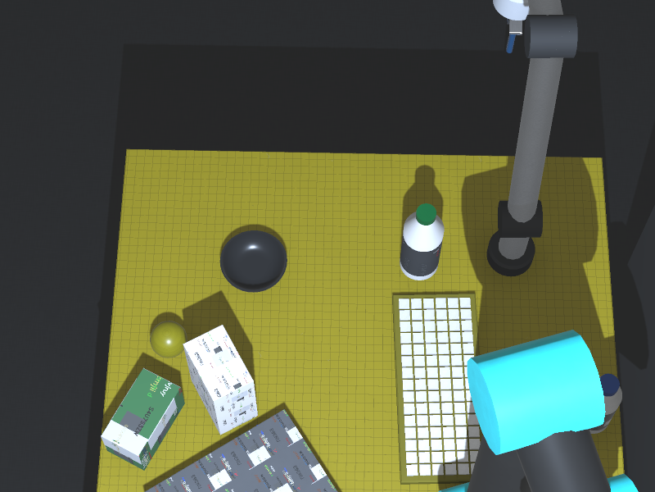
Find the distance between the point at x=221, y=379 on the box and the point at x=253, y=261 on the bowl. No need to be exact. 1 ft
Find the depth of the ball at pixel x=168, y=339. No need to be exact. Estimated at 7 ft.
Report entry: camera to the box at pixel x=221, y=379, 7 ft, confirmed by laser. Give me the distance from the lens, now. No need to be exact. It's 7 ft.
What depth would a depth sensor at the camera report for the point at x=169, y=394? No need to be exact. The camera is 7 ft from the point at x=169, y=394.
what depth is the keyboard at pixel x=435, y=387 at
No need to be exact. That's 7 ft.
